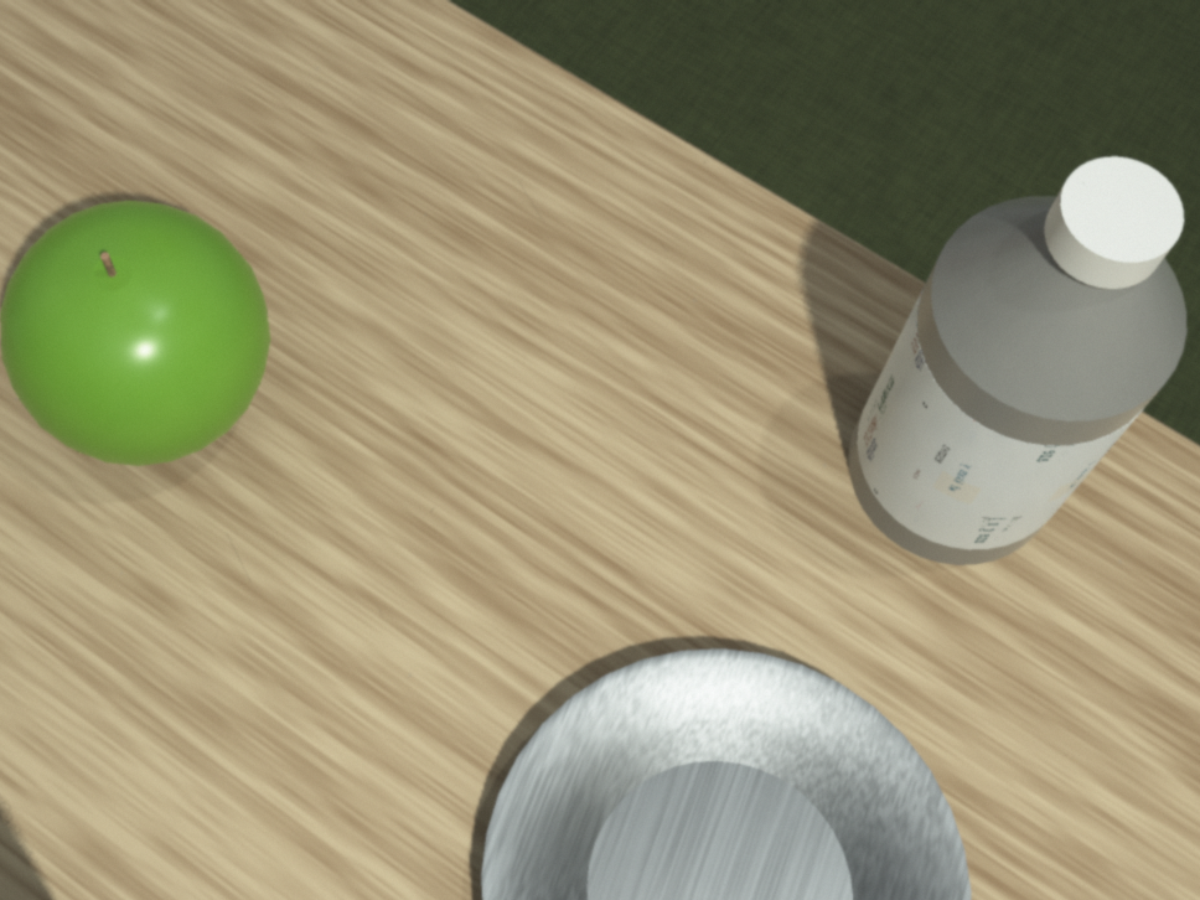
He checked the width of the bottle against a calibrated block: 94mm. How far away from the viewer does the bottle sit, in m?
0.611
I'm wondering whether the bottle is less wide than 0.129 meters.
yes
